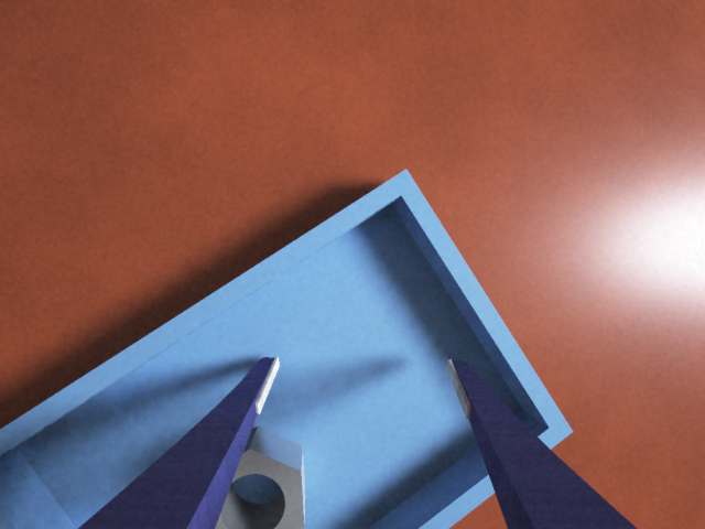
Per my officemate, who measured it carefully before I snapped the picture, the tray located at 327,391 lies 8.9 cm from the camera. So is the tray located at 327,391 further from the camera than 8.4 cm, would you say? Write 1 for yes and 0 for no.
1
